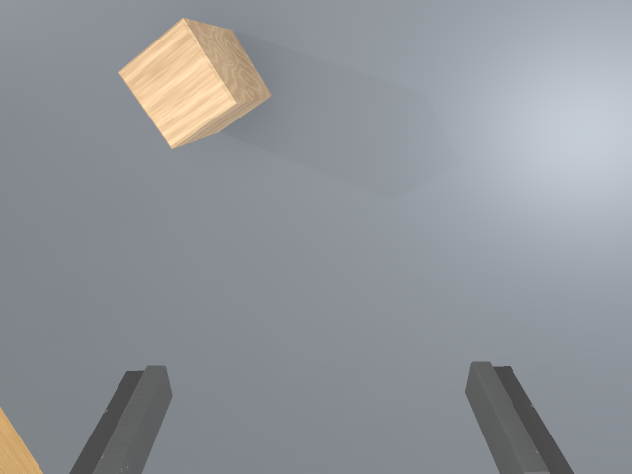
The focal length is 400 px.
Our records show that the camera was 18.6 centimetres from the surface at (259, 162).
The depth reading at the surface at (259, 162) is 18.6 centimetres.
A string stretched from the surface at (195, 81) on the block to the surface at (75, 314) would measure 18 centimetres.
